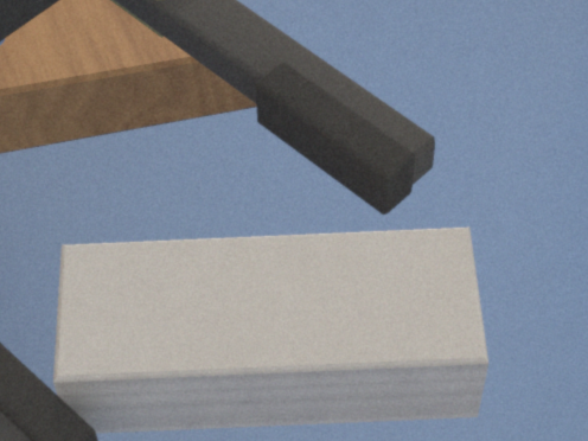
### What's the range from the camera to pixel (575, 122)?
Somewhere near 1885 mm.

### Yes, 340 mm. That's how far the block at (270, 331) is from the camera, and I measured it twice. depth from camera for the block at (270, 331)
340 mm, going by the figure you gave.

